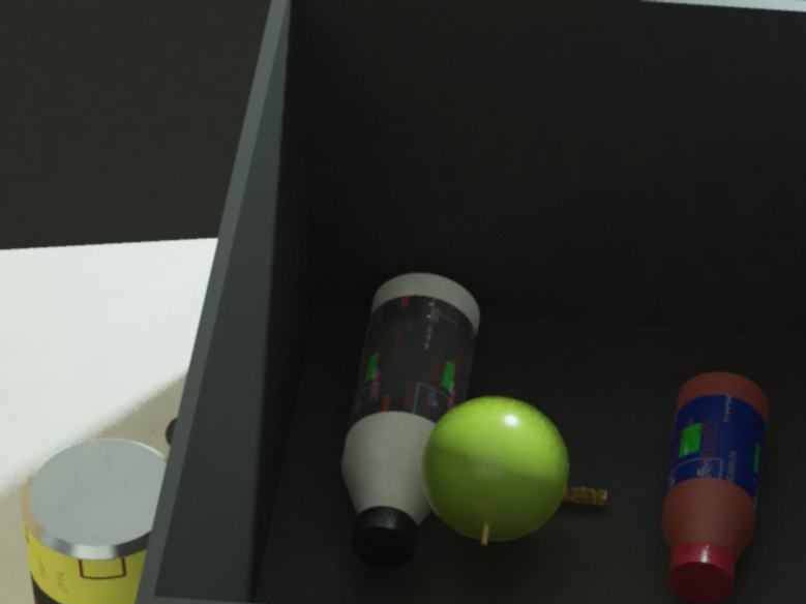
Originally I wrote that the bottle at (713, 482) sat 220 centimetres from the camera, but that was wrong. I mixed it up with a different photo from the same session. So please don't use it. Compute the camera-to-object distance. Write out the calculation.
Real span ~ 4.3 cm
Edge pixels: (666, 482), (757, 493)
Span in the image = sqrt((757 - 666)**2 + (493 - 482)**2) = 92 px
Focal length ~ 5000 px
Depth = focal length * real span / span in the image = 5000 * 4.3 / 92 = 233.7 cm
